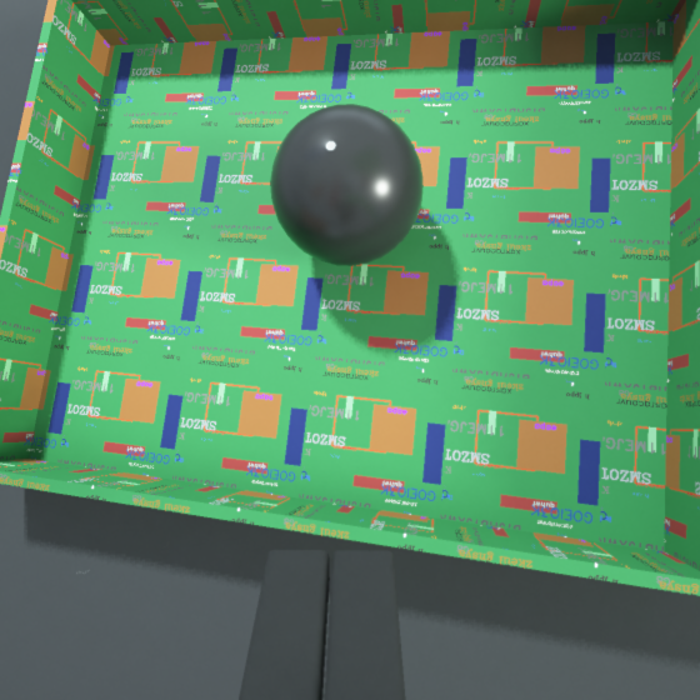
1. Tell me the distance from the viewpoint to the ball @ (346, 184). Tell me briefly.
Its depth is about 15.2 cm.
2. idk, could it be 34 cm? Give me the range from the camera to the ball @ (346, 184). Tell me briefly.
Roughly 15.2 cm.
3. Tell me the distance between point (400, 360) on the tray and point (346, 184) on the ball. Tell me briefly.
Roughly 7.4 cm.
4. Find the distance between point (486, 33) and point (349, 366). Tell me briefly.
It comes to 15.9 cm.
